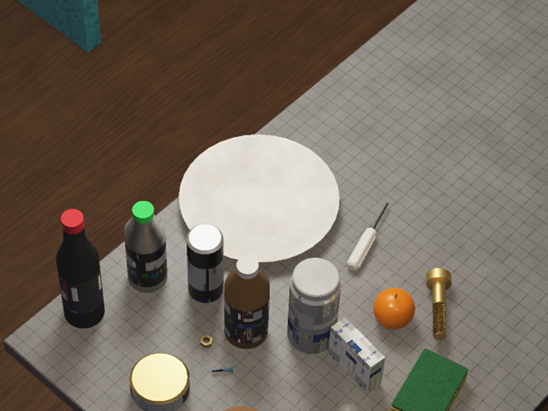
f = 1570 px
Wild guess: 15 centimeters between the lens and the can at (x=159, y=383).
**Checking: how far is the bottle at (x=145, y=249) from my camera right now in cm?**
Somewhere near 224 centimeters.

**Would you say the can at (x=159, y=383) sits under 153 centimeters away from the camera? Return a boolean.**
False

